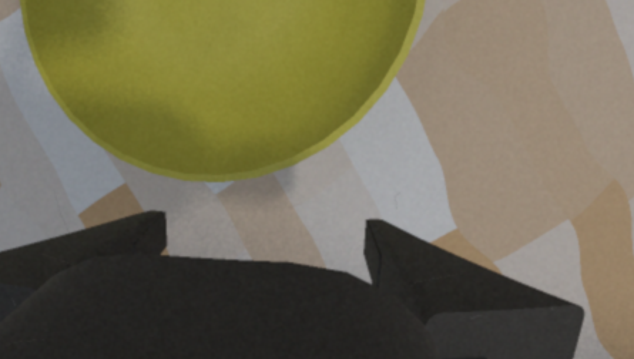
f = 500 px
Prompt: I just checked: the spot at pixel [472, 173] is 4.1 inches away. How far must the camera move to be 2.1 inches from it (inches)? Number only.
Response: 2

